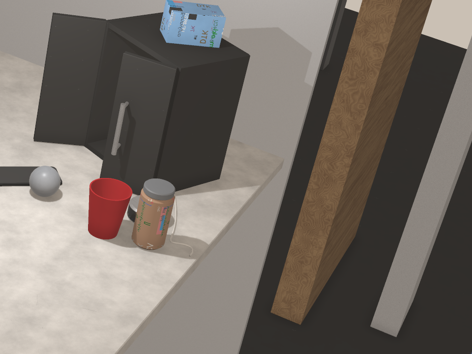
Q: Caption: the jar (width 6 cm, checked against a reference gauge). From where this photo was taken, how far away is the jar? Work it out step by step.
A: Physical span ~ 6.0 cm (as stated)
Edges: (137, 210), (170, 217)
Span in pixels = sqrt((170 - 137)**2 + (217 - 210)**2) = 34 px
Focal length ~ 1120 px
Distance = focal length * physical span / span in pixels = 1120 * 6.0 / 34 = 197.6 cm
